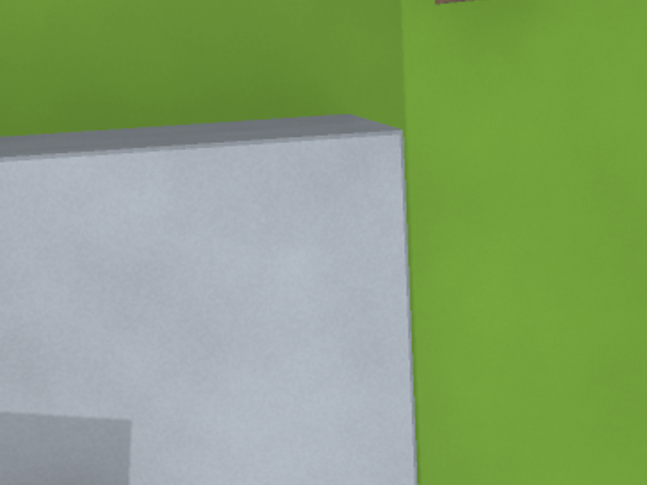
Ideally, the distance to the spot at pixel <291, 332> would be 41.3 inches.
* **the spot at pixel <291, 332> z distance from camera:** 8.3 inches.
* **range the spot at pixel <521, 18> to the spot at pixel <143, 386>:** 5.5 inches.
